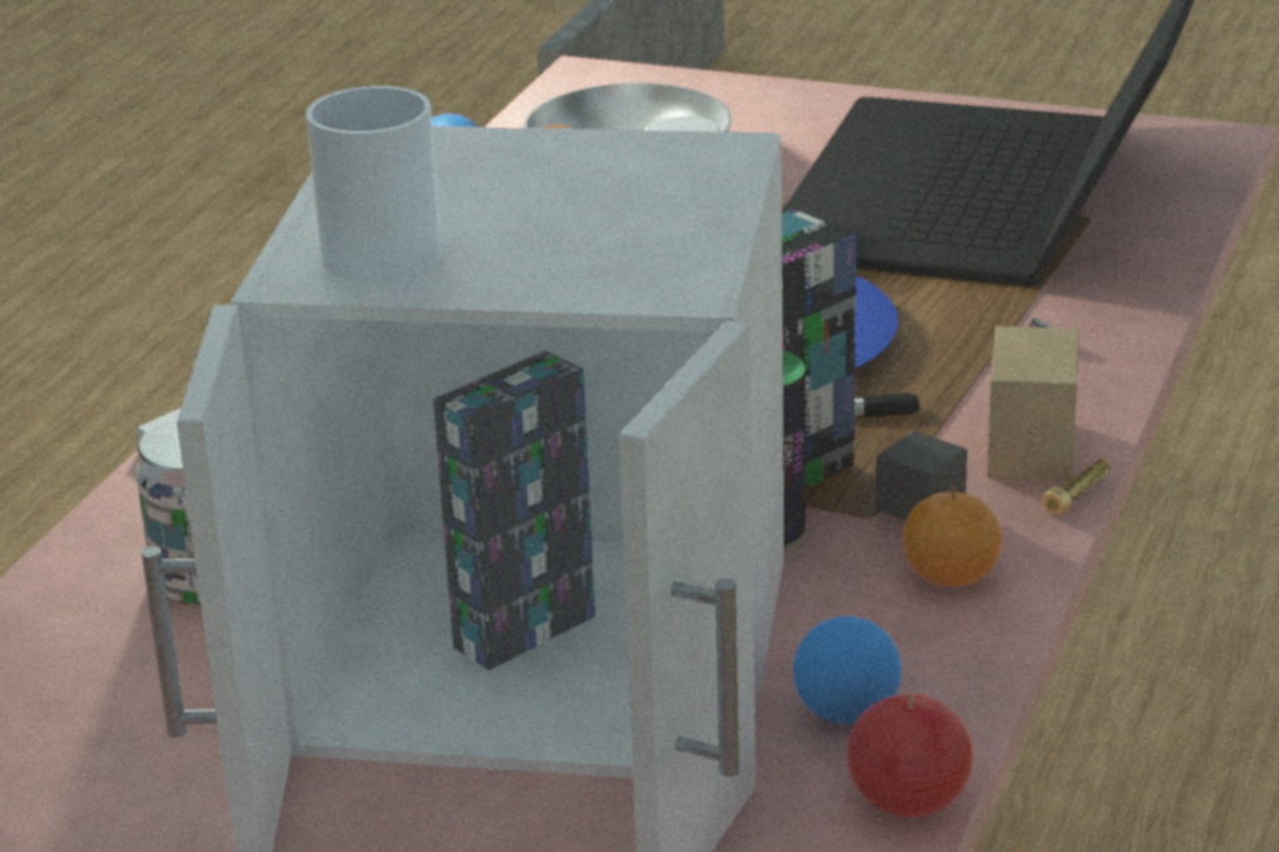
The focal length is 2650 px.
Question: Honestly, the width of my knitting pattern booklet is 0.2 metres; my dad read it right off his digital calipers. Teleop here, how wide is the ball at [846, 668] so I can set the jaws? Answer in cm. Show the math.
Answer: Distance ≈ 160.8 cm
Endpoints: (800, 698), (889, 636)
Apparent size = √((889 − 800)² + (698 − 636)²) = 108 px
Actual size = distance × apparent size / focal length = 160.8 × 108 / 2650 = 6.6 cm
